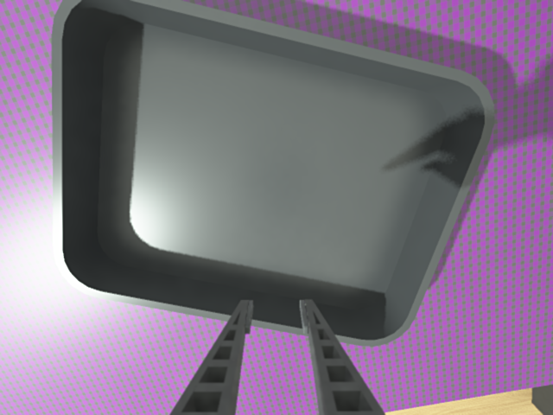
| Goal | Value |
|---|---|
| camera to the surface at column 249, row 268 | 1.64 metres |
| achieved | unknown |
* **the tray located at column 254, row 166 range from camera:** 0.24 metres
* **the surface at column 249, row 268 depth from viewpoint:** 0.26 metres
